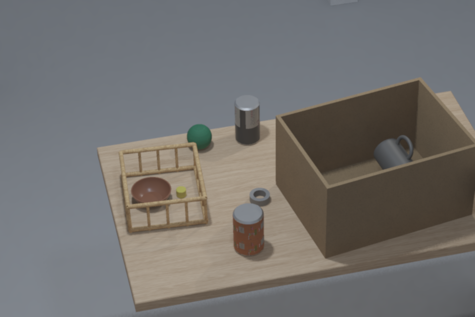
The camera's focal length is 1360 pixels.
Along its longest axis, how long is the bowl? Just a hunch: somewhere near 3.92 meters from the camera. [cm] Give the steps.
Depth ≈ 342.4 cm
Endpoints: (131, 191), (170, 187)
Size in pixels = √((170 − 131)² + (191 − 187)²) = 39 px
Actual size = depth × size in pixels ÷ focal length = 342.4 × 39 ÷ 1360 = 9.8 cm
